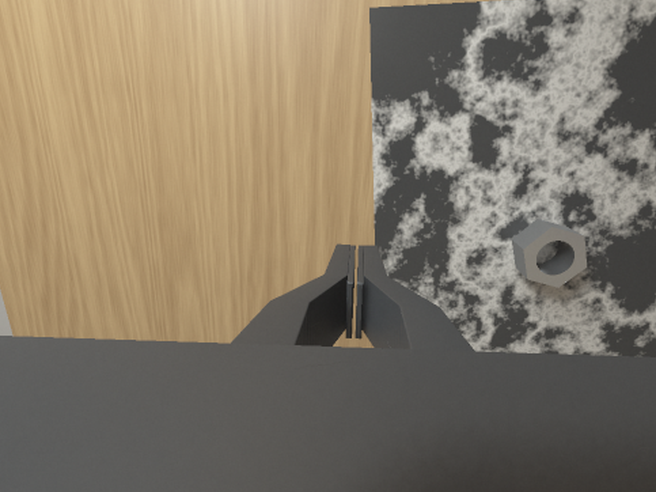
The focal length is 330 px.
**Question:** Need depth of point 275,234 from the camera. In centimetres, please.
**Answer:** 25.1 cm, roughly.

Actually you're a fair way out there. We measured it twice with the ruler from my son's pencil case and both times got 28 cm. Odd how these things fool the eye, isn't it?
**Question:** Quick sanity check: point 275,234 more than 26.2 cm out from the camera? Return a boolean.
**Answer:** True

